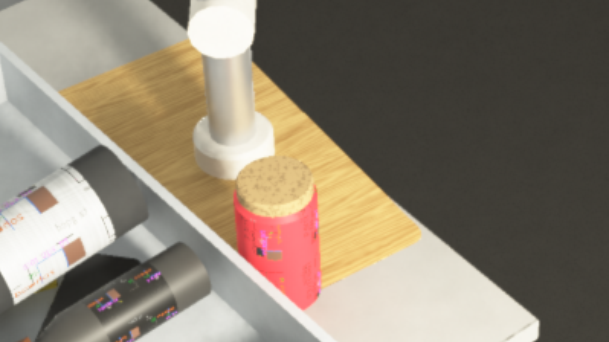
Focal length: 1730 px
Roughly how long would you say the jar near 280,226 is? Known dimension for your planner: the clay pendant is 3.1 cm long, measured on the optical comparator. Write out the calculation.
Depth ≈ 165.2 cm
Edges: (273, 156), (279, 290)
Span in the image = sqrt((279 - 273)^2 + (290 - 156)^2) = 134 px
Real span = depth * span in the image / focal length = 165.2 * 134 / 1730 = 12.8 cm
